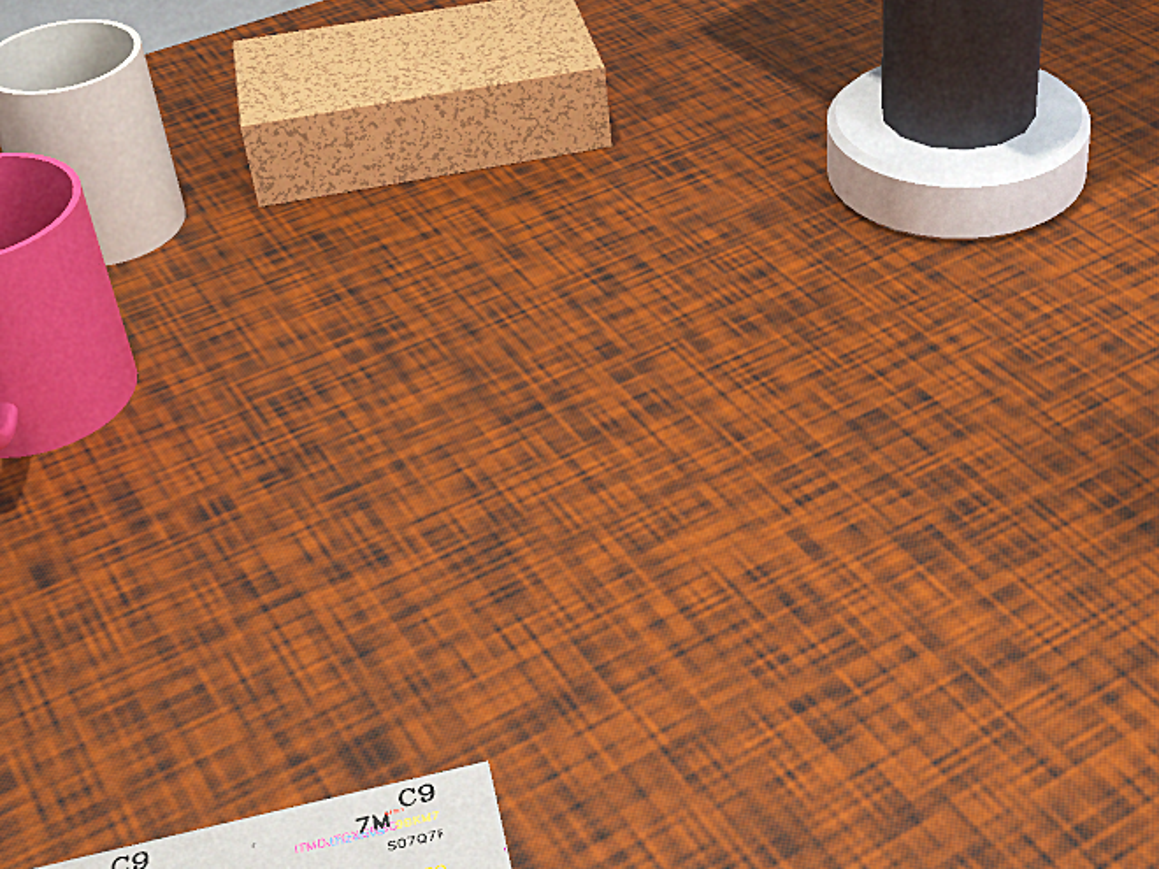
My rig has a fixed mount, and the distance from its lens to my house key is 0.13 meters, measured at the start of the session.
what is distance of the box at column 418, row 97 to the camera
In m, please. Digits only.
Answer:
0.855
